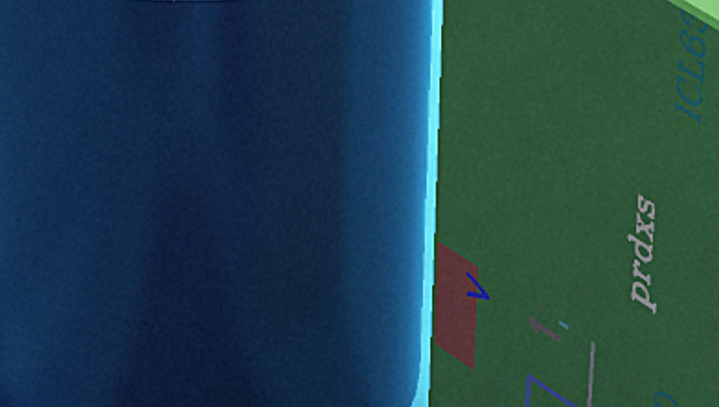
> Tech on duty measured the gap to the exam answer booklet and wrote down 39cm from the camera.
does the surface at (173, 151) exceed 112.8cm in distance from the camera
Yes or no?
No.
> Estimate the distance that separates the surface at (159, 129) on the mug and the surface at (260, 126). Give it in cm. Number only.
1.5
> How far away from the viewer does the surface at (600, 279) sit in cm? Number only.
68.3
